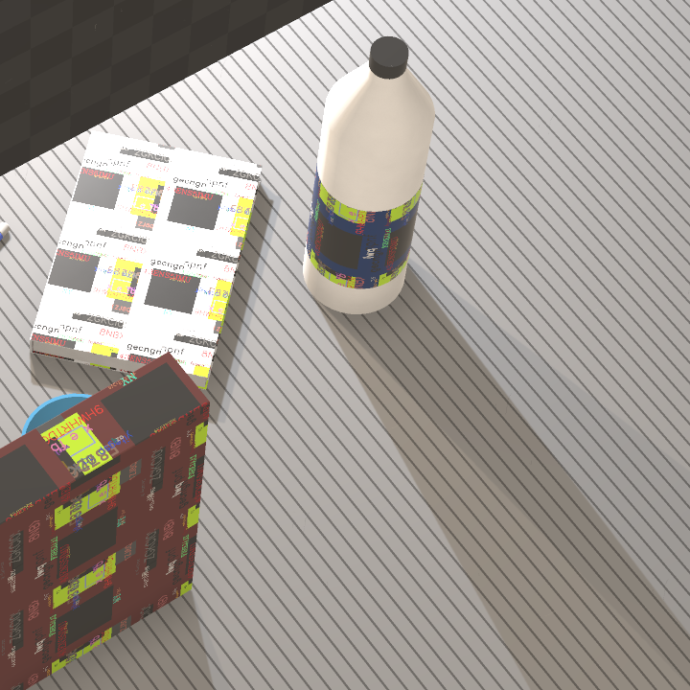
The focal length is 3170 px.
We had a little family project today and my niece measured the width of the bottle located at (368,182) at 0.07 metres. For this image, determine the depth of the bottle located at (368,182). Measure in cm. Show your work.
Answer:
Physical size ≈ 7.0 cm, as given
Edges: (316, 165), (422, 184)
Size in pixels = √((422 − 316)² + (184 − 165)²) = 108 px
Distance = focal length × physical size / size in pixels = 3170 × 7.0 / 108 = 205.5 cm
